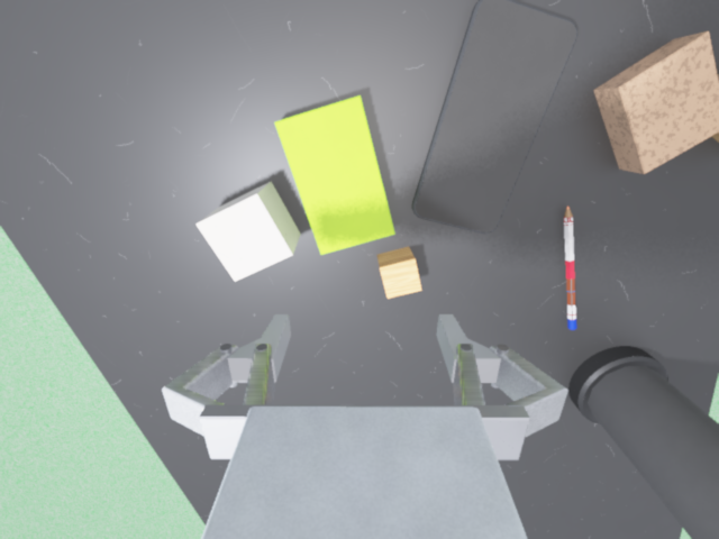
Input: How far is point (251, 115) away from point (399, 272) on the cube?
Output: As the crow flies, point (399, 272) on the cube to point (251, 115) is 16.2cm.
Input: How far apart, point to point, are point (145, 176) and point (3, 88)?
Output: The distance from point (145, 176) to point (3, 88) is 10.2cm.
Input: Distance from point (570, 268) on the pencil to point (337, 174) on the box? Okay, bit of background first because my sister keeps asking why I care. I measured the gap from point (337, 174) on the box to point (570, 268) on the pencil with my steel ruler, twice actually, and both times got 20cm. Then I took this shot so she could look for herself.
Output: The segment joining point (337, 174) on the box and point (570, 268) on the pencil has a length of 20cm.
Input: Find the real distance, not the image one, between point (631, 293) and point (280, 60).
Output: From point (631, 293) to point (280, 60) it is 33.1cm.
